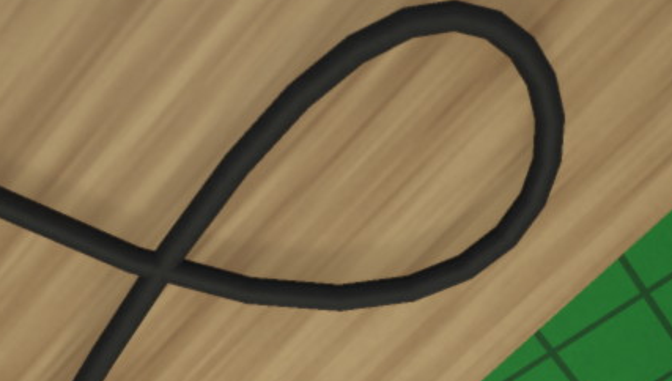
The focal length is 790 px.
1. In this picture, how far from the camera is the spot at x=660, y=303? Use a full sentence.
Relative to the camera, the spot at x=660, y=303 sits at a depth of 172 millimeters.
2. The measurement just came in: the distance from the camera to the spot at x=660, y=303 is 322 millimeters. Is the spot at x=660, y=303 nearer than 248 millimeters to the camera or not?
No.
